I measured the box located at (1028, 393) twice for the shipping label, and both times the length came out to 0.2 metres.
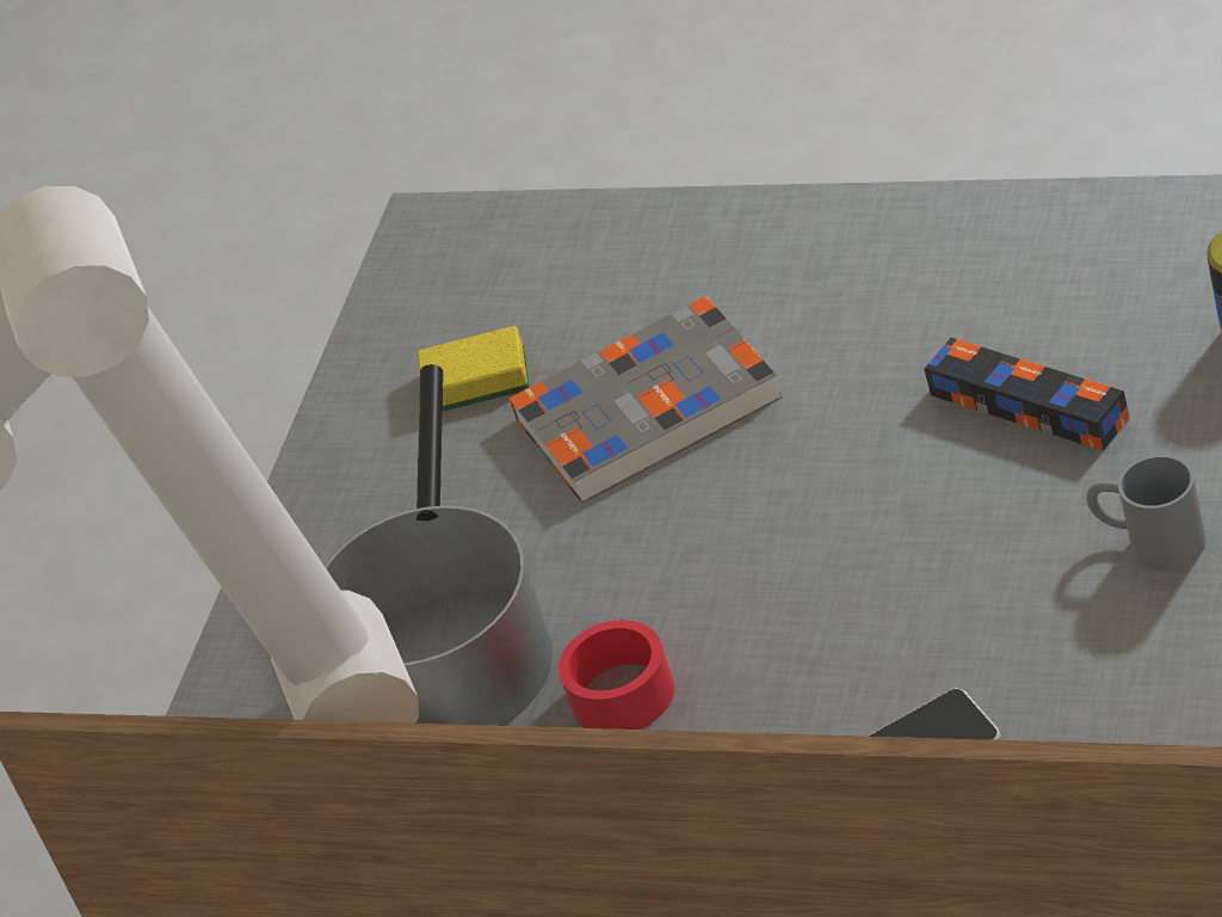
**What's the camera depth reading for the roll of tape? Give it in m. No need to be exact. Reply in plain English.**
The camera is separated from the roll of tape by 3.5 metres.

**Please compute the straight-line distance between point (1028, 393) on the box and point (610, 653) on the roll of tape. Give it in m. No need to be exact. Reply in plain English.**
From point (1028, 393) on the box to point (610, 653) on the roll of tape it is 0.5 metres.

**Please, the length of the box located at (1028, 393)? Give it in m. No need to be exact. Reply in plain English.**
The overall length of the box located at (1028, 393) works out to 0.2 metres.

